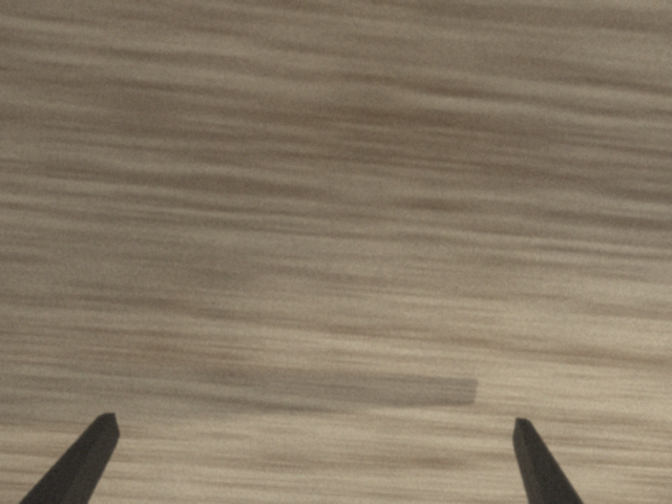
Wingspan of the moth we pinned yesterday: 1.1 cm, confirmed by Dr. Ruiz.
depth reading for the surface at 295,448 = 13.8 cm.
